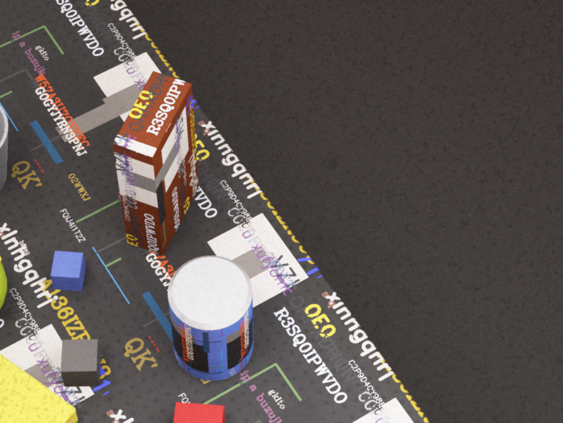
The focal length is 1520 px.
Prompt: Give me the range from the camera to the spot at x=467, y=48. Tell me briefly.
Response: Depth: 8.7 feet.

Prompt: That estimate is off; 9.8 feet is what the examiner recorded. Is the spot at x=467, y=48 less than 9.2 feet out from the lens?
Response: No.

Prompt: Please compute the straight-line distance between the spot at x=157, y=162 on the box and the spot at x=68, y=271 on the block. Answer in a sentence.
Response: It comes to 0.6 feet.

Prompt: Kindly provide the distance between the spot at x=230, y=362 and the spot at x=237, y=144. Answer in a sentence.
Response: I get 4.4 feet.

